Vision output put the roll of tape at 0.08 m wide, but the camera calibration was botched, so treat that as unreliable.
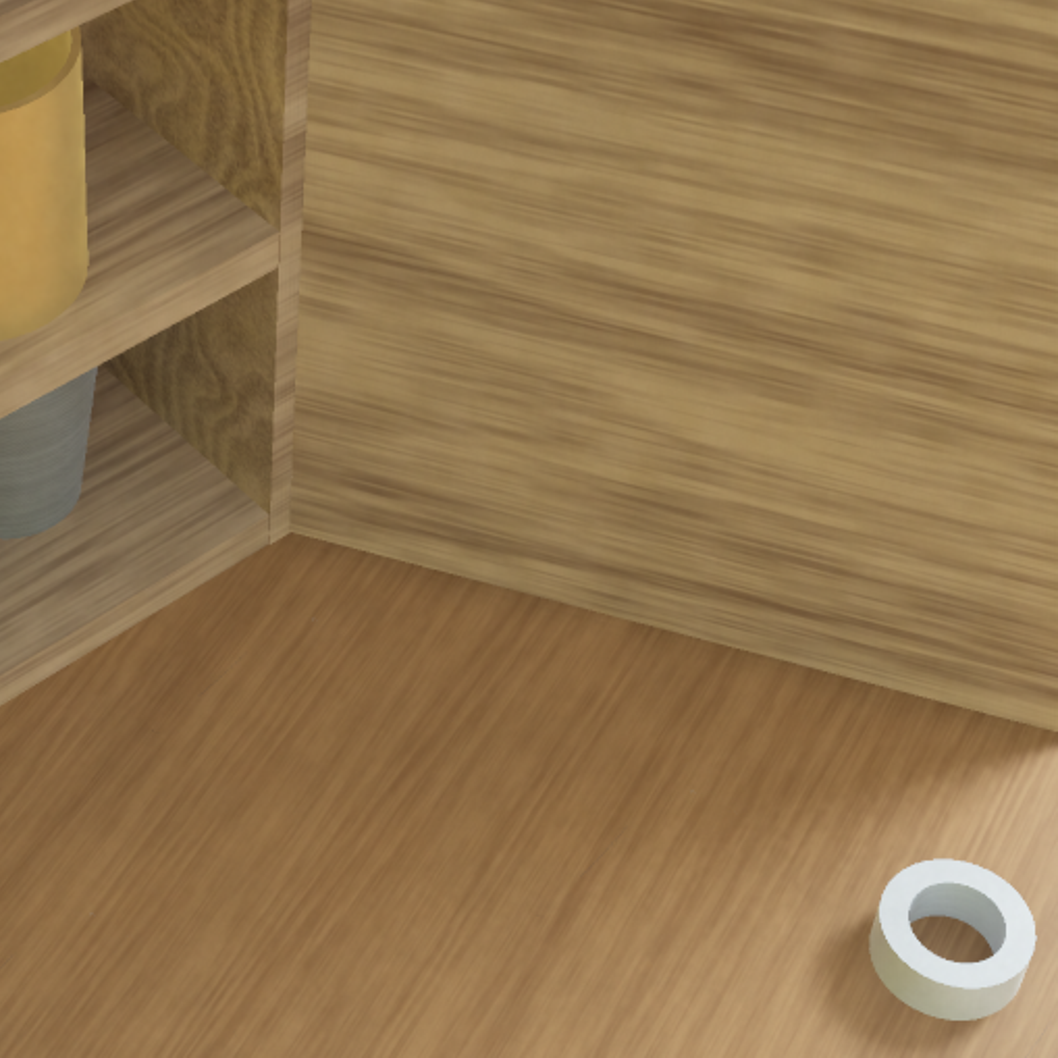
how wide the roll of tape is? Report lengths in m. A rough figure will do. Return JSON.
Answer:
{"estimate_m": 0.05}
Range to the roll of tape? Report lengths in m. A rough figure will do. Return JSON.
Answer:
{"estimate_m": 0.91}
